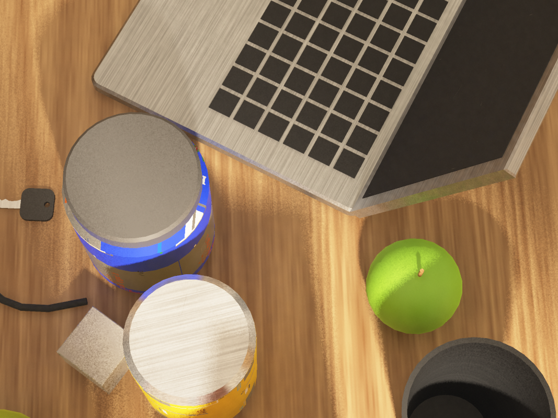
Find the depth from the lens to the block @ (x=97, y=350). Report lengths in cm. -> 68.8 cm
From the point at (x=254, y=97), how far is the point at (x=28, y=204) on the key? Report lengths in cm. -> 16.9 cm
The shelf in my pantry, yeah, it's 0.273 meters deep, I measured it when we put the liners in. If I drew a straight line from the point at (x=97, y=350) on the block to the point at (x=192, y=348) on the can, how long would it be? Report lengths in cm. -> 9.8 cm
